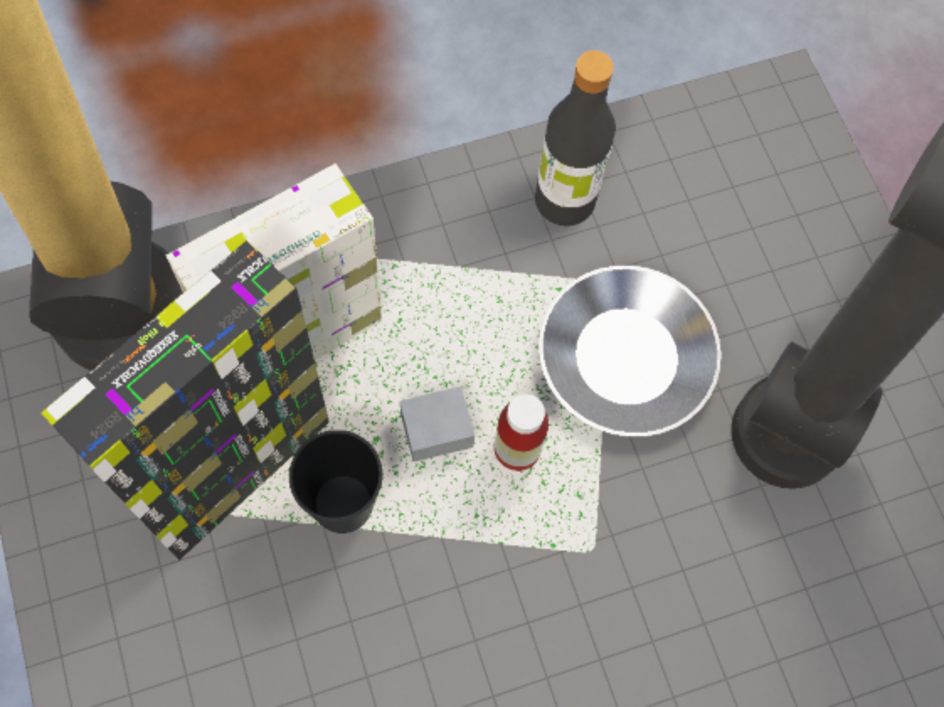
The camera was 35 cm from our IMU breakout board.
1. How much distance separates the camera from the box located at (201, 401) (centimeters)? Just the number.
84.8
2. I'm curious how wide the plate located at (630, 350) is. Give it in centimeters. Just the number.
16.3
